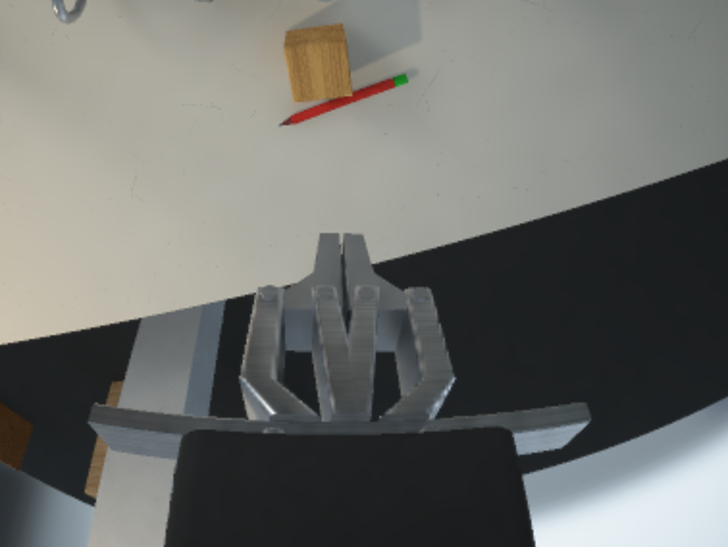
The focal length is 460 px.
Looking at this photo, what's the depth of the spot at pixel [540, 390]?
about 247.8 cm
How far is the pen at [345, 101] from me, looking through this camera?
about 40.7 cm
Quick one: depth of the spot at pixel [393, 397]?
about 232.5 cm
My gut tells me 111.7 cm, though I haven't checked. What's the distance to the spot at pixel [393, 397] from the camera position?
about 232.5 cm
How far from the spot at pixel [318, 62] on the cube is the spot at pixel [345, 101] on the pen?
about 7.4 cm
